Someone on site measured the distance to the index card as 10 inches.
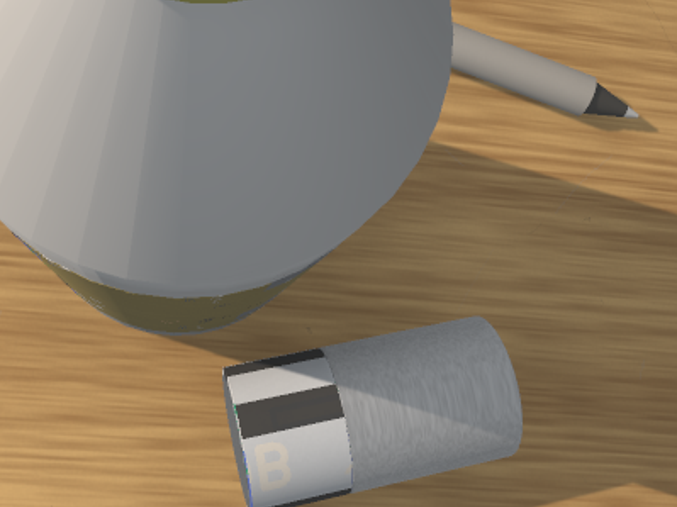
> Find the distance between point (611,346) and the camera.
9 inches
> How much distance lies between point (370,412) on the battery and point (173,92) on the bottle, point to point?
5 inches
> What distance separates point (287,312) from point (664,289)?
4 inches
